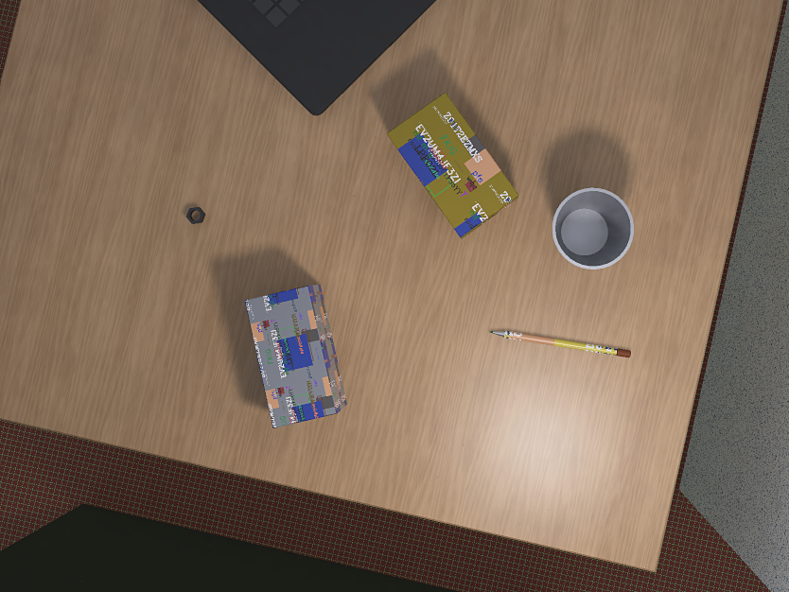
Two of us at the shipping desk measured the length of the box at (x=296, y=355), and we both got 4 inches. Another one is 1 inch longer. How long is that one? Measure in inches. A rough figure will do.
5

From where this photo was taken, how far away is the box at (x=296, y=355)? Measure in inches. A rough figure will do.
34

